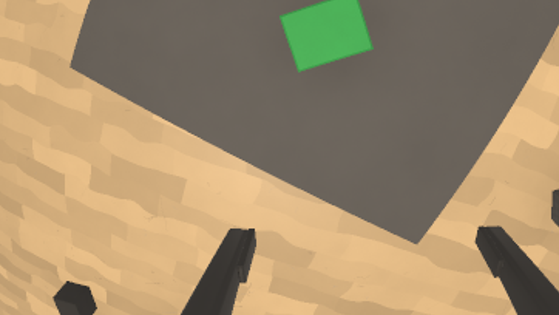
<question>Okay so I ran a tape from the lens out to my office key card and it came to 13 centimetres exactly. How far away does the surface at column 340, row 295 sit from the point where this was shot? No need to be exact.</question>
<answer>I'd estimate 31 centimetres.</answer>
